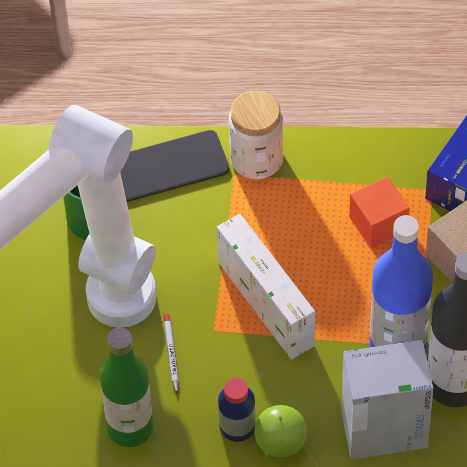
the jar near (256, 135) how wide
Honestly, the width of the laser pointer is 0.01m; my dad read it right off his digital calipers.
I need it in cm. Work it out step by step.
Distance from the camera: about 344.9 cm
Edge pixels: (229, 134), (282, 134)
Apparent size = 282 - 229 = 53 px
Focal length: about 2570 px
True size = distance from the camera * apparent size / focal length = 344.9 * 53 / 2570 = 7.1 cm
